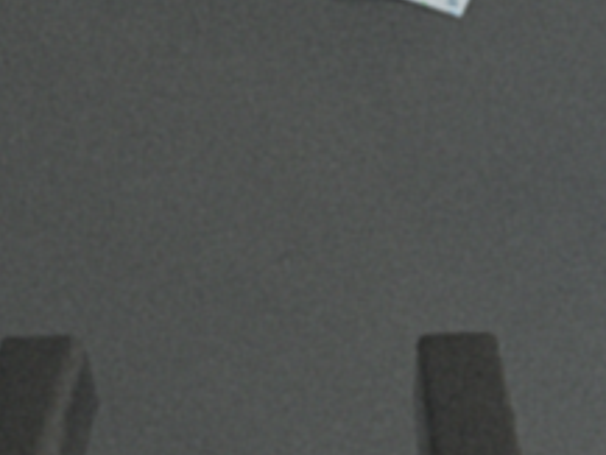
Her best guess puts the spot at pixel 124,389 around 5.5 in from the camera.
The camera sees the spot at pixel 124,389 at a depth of 18.5 in.
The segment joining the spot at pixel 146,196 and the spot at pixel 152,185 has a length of 0.3 in.
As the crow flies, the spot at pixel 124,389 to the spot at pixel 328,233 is 6.3 in.
